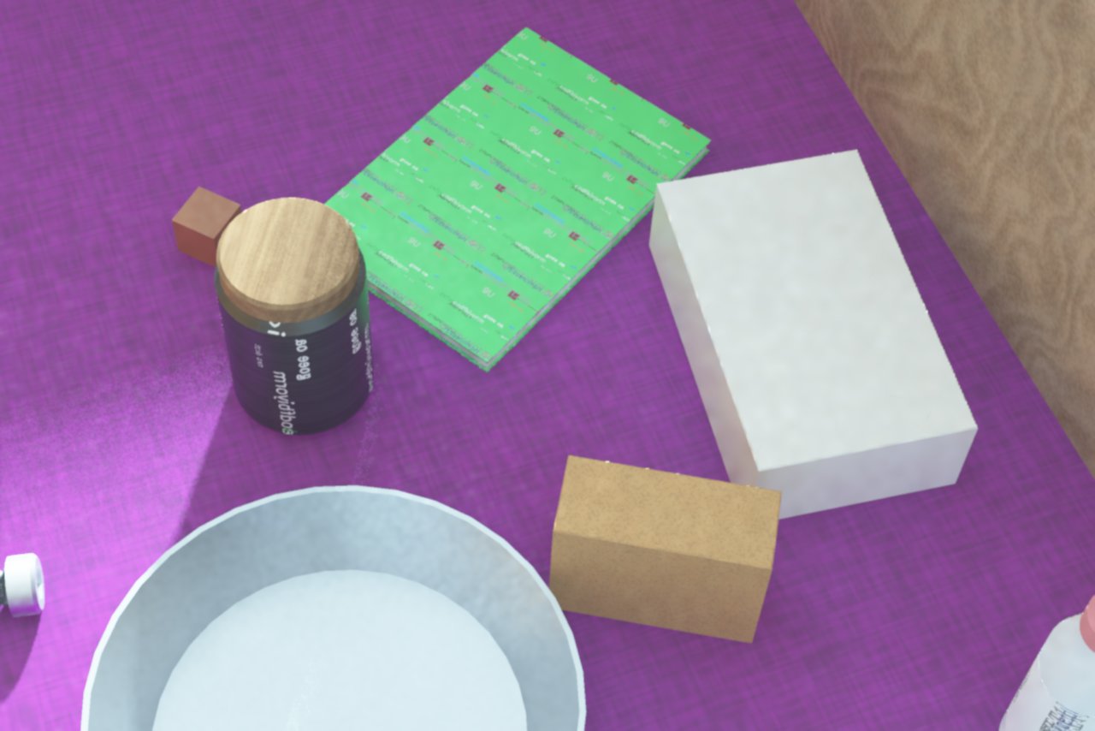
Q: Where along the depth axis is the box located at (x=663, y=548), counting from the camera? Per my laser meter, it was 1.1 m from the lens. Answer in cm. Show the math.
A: Depth = 110.0 cm (given)
So the depth is 110.0 cm.
